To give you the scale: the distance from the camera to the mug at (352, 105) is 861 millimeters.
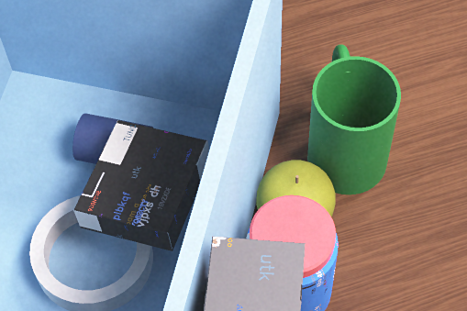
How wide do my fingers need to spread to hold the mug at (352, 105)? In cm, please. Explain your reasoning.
Distance from the camera: about 86.1 cm (given)
Edges: (311, 112), (393, 130)
Apparent size = sqrt((393 - 311)^2 + (130 - 112)^2) = 84 px
Focal length: about 1080 px
Real size = distance from the camera * apparent size / focal length = 86.1 * 84 / 1080 = 6.7 cm
